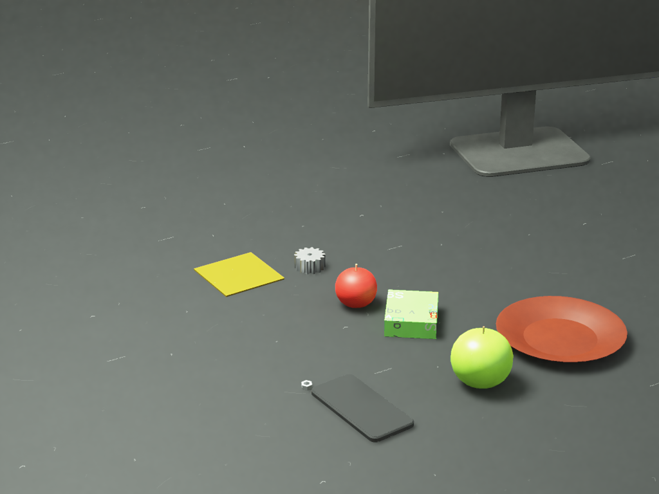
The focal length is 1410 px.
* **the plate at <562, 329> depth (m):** 1.98
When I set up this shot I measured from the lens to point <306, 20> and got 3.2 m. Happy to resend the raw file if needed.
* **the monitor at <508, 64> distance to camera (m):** 2.43
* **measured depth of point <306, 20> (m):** 3.2
